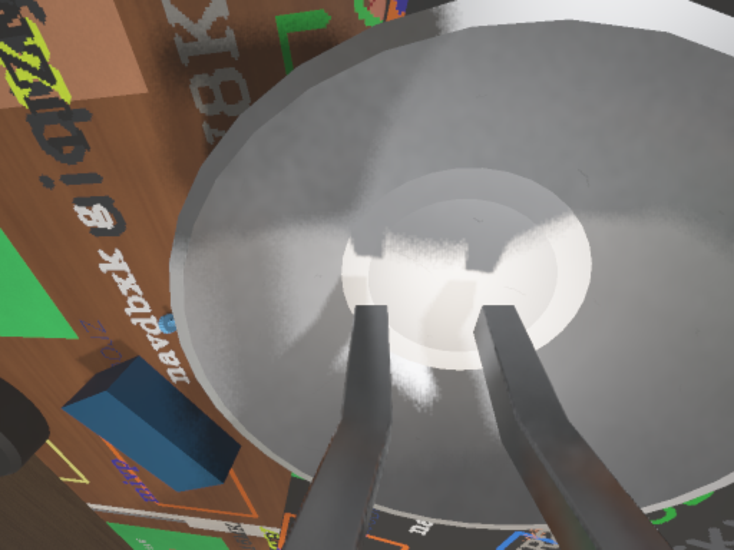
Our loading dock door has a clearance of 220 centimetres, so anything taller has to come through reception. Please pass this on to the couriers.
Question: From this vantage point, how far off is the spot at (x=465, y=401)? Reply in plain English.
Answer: Seen from the camera, the spot at (x=465, y=401) lies at a depth of 12.4 centimetres.

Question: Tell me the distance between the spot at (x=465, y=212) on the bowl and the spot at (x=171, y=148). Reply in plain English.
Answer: The Euclidean distance from the spot at (x=465, y=212) on the bowl to the spot at (x=171, y=148) measures 8.5 centimetres.

